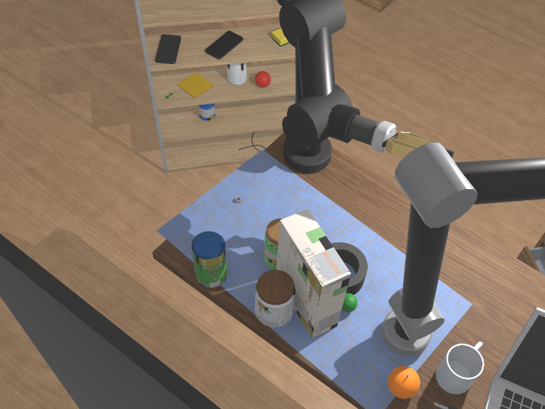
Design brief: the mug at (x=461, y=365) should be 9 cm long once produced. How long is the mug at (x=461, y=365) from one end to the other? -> 10.8 cm end to end.
